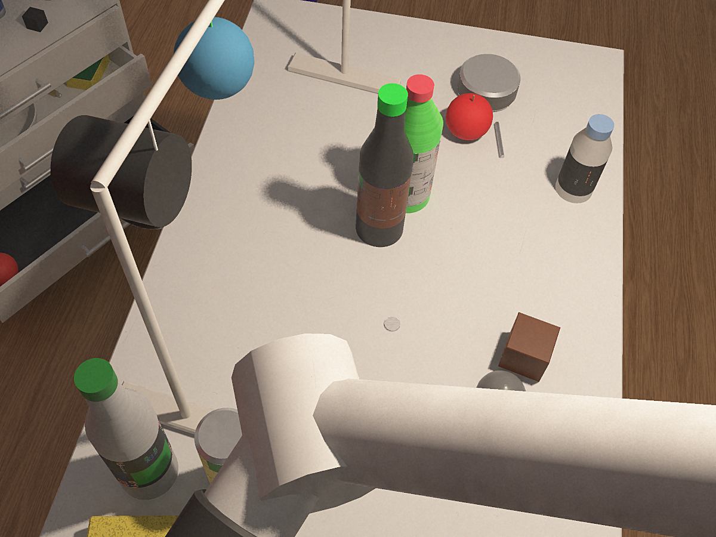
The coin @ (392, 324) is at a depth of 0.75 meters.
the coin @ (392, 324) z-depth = 0.75 meters
